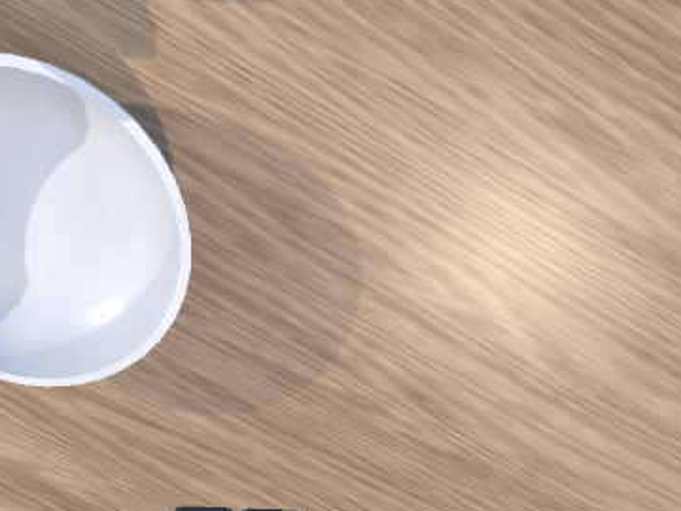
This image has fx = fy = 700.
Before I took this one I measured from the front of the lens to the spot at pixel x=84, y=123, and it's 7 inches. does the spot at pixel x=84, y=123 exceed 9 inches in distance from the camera no
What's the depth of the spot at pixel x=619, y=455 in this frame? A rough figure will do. approx. 9 inches
